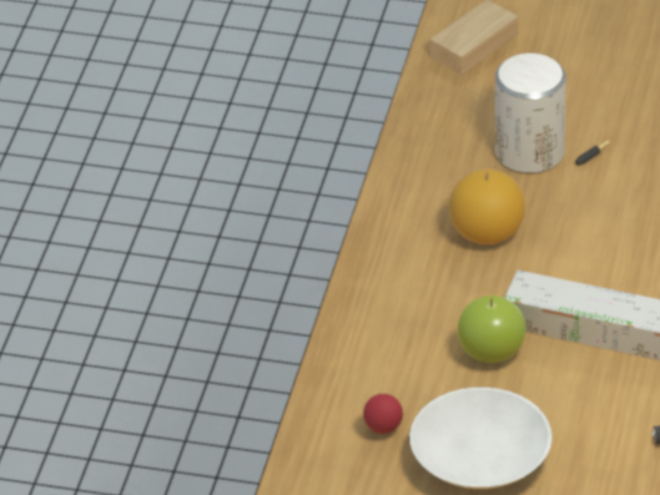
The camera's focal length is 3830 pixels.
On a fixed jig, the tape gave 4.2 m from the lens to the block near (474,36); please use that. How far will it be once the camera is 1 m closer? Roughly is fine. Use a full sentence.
It works out to 3.2 m.

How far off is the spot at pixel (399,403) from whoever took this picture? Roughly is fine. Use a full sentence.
The range from the camera to the spot at pixel (399,403) is 3.8 m.

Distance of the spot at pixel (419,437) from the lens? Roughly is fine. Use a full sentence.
The spot at pixel (419,437) is at a depth of 3.7 m.

